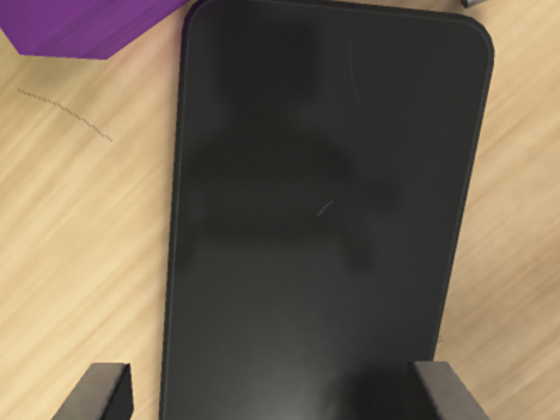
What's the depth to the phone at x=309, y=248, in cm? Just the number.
13.9
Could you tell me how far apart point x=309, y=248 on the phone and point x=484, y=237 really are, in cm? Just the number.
4.6
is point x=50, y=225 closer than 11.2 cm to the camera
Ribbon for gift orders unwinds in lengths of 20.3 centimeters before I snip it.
no
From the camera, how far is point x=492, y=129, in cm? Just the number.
14.2
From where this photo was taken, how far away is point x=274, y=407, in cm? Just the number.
15
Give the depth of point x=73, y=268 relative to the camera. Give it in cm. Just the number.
14.8
